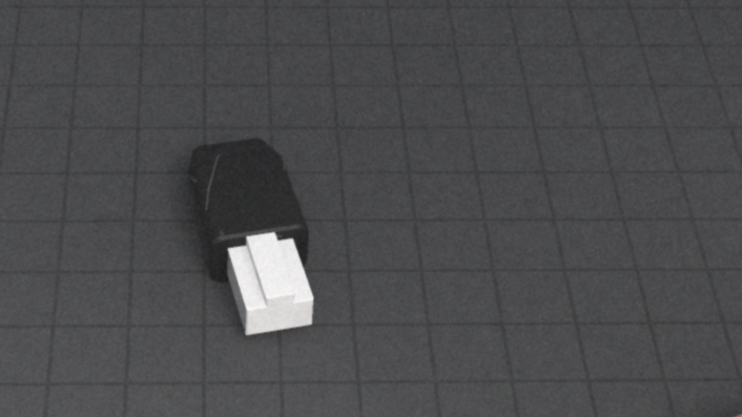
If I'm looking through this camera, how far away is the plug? 29.8 cm
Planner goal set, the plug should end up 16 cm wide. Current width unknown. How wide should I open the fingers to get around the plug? 1.9 cm
